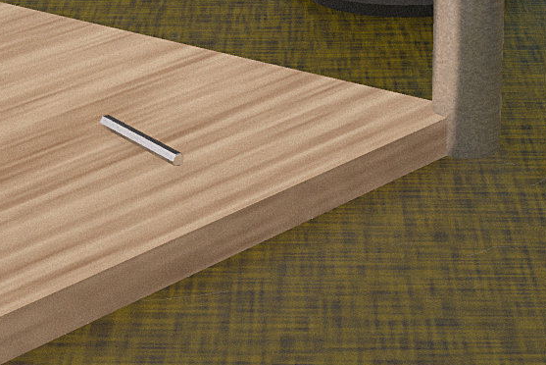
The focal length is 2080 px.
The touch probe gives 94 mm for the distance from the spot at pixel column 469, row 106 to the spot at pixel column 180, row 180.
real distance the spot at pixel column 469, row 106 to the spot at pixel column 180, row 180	94 mm
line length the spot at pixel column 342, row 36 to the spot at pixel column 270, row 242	191 mm
